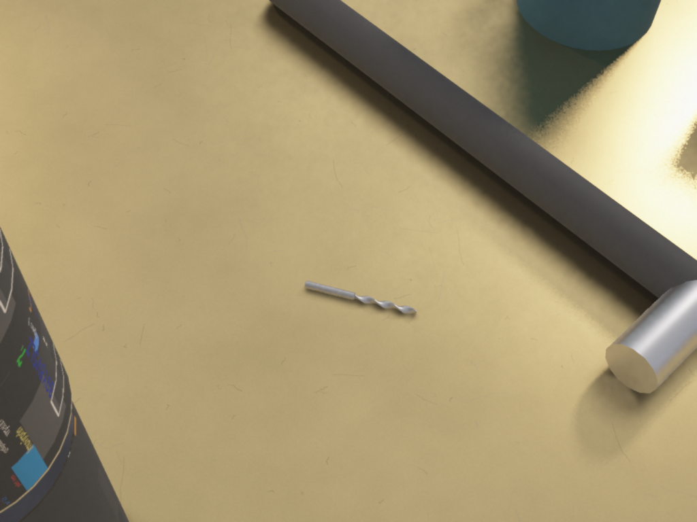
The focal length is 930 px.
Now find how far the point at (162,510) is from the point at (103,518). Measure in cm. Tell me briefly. About 6.9 cm, straight-line.
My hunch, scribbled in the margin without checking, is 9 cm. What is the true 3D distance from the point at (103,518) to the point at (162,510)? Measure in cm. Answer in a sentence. The distance is about 6.9 cm.
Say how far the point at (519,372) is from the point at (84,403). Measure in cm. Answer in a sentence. They're about 19.2 cm apart.
